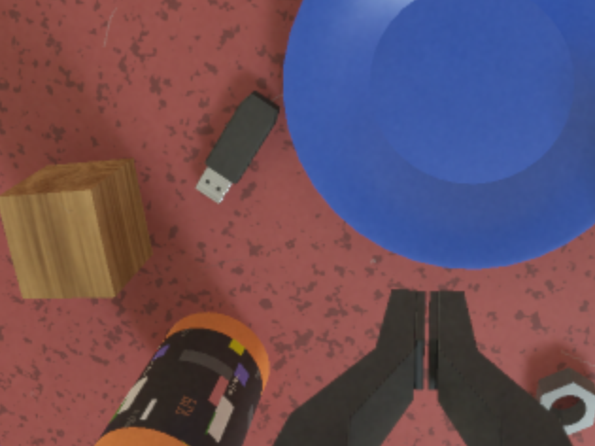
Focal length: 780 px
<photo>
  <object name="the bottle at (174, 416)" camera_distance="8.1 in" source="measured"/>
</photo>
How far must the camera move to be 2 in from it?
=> 6.1 in
